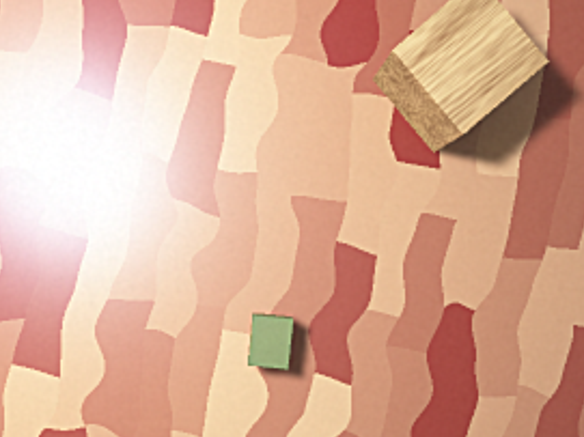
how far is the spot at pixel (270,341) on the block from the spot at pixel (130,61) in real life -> Around 0.185 m.
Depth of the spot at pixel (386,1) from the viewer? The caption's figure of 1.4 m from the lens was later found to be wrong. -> Around 0.441 m.
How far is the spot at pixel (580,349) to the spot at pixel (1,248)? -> Around 0.353 m.
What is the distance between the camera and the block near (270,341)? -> Around 0.398 m.
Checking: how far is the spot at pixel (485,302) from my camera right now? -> Around 0.432 m.
